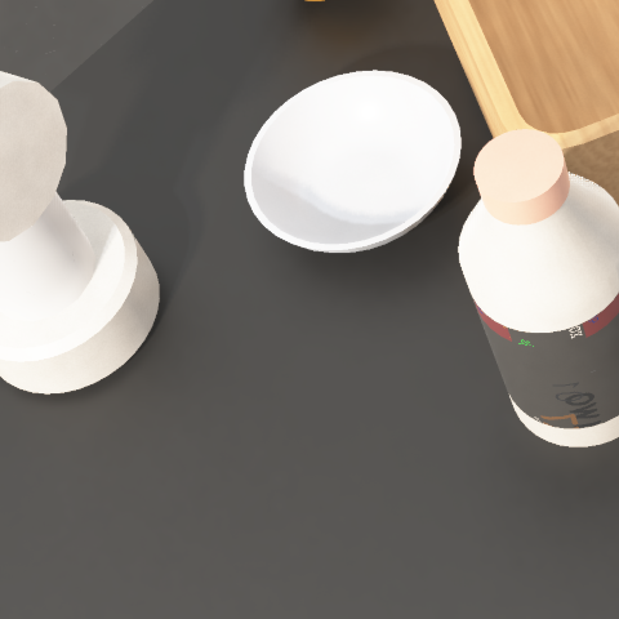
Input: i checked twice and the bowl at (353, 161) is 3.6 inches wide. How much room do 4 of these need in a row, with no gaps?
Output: Going by the figure you gave, it's 14.4 inches.
